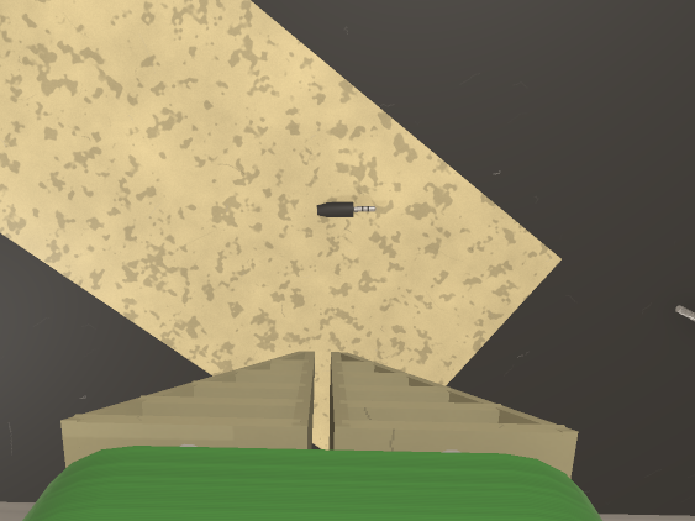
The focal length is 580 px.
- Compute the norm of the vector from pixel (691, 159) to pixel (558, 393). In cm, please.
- 17.6 centimeters
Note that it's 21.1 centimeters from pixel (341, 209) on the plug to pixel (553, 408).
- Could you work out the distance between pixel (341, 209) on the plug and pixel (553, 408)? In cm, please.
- It's 21.1 centimeters.
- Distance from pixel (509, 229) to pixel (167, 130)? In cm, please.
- Straight line: 22.5 centimeters.
